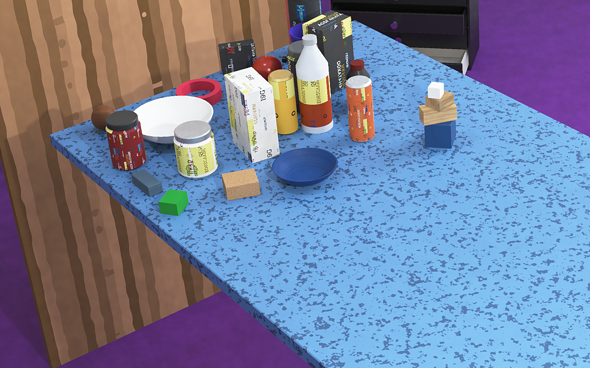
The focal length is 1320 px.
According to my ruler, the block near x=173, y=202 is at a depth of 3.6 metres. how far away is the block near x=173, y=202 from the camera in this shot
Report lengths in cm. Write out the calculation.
Depth = 360.0 cm (given)
Answer: 360.0 cm
